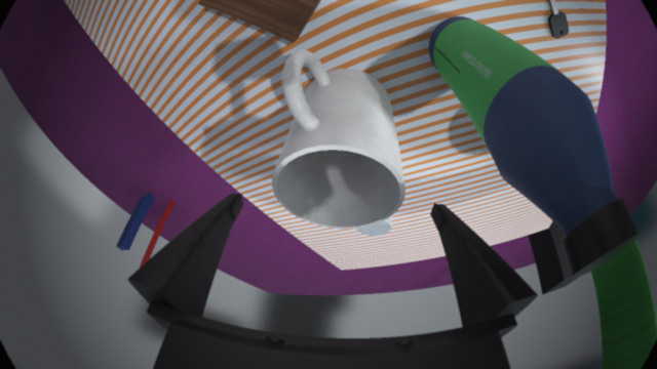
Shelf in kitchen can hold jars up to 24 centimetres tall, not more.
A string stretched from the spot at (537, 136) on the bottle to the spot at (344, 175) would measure 16 centimetres.
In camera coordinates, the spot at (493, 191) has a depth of 26 centimetres.
